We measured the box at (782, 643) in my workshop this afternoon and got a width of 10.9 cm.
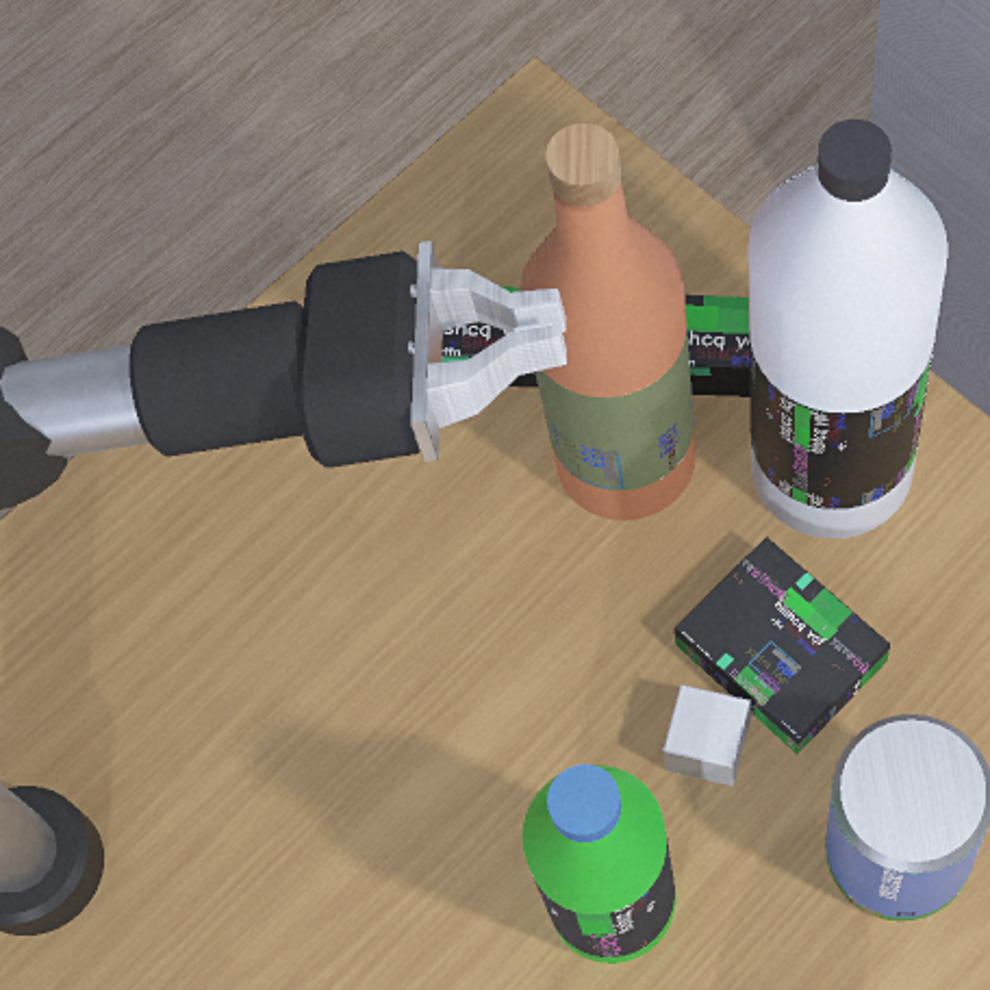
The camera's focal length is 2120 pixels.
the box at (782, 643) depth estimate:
129.3 cm.
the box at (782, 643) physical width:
10.9 cm.
